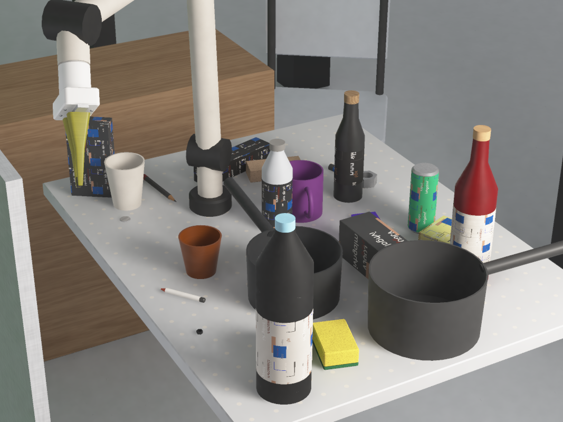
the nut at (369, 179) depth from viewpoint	2.44 m
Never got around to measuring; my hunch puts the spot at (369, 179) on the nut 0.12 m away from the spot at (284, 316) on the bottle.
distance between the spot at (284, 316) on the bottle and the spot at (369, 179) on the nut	0.76 m
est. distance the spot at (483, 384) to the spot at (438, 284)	1.41 m
